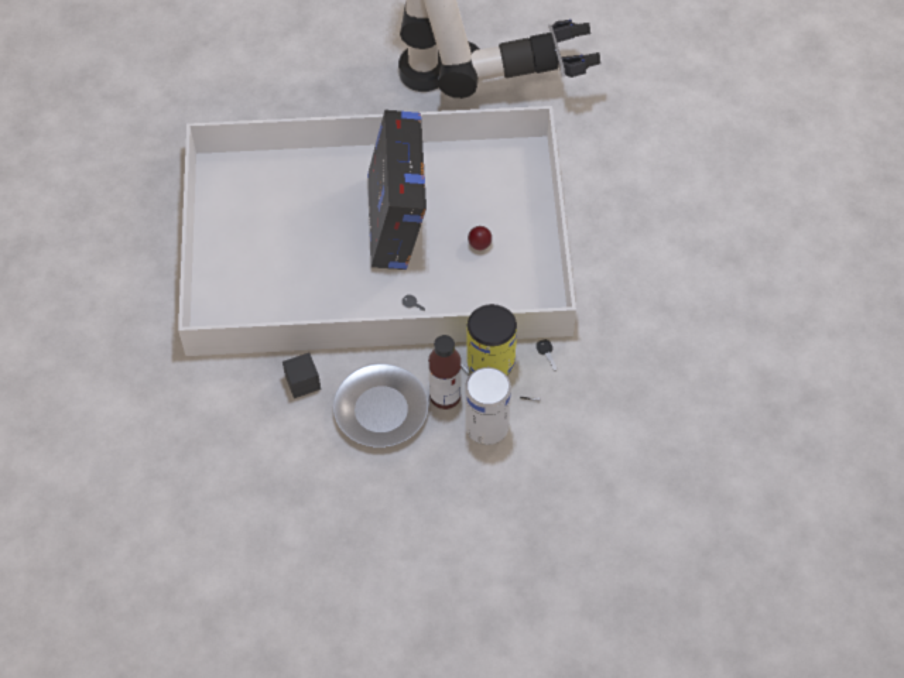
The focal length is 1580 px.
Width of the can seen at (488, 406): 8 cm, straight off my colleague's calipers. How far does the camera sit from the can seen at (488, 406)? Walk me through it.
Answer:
Actual size ≈ 8.0 cm (your figure)
Edges: (465, 406), (509, 406)
Size in pixels = 509 - 465 = 44 px
Depth = focal length × actual size / size in pixels = 1580 × 8.0 / 44 = 287.3 cm
